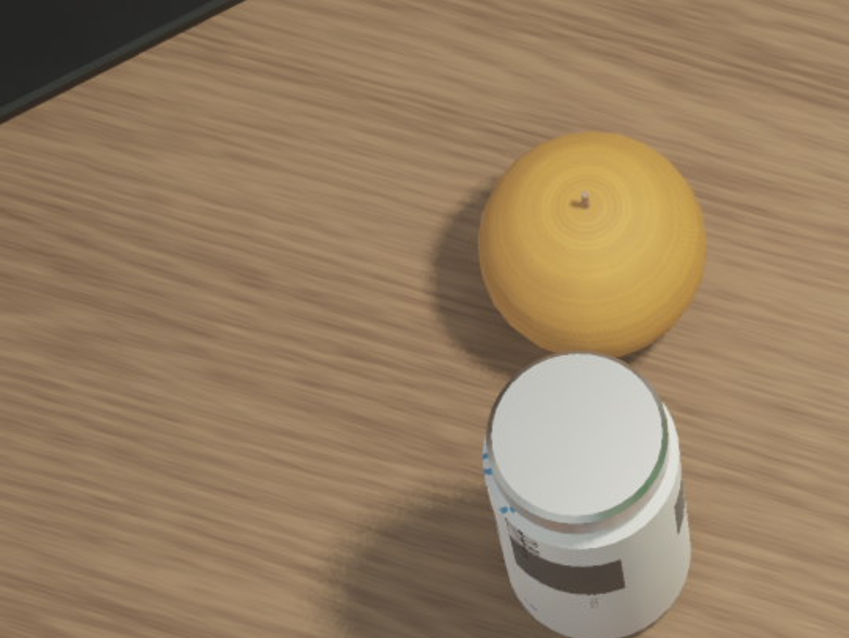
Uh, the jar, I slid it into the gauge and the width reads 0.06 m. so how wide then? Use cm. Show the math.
Actual size: about 6.0 cm (from the question)
There's nothing to calculate: the width is 6.0 cm.
